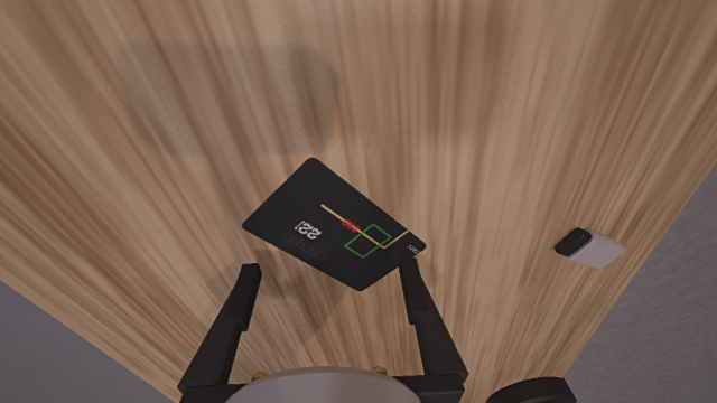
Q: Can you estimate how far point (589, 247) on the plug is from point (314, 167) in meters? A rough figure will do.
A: about 0.16m
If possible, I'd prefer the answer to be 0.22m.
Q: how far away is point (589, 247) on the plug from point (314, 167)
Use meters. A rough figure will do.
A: about 0.16m
